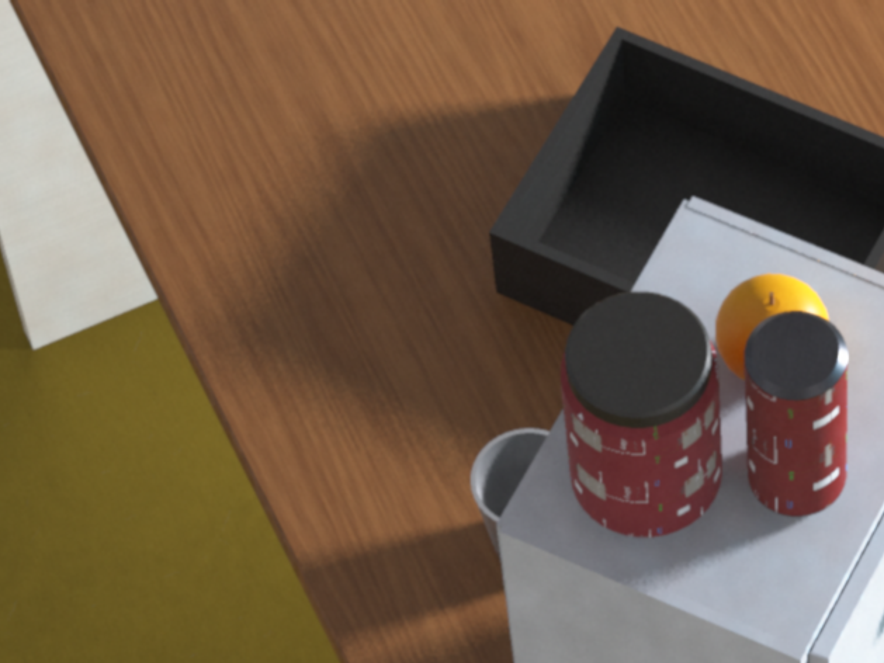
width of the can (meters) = 0.05
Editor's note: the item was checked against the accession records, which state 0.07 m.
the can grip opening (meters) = 0.07
